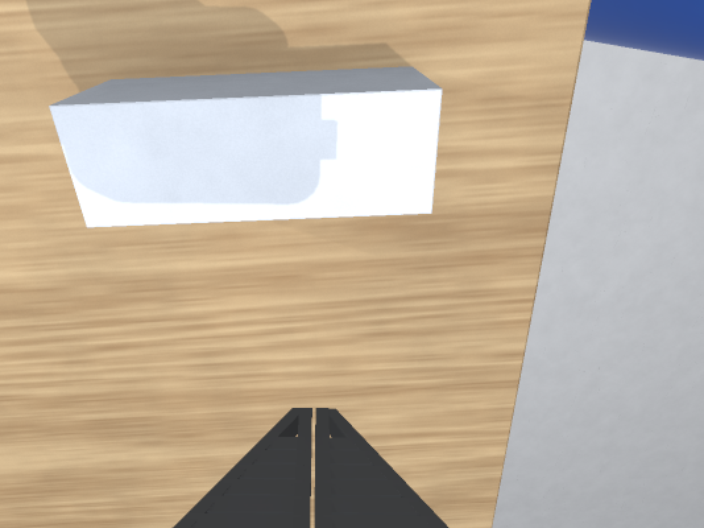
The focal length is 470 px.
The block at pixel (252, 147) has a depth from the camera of 18.4 cm.
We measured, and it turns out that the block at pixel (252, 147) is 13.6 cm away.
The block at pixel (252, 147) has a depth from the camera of 13.6 cm.
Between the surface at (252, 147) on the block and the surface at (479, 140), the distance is 9.6 cm.
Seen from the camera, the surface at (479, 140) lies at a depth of 18.9 cm.
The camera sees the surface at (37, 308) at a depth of 21.2 cm.
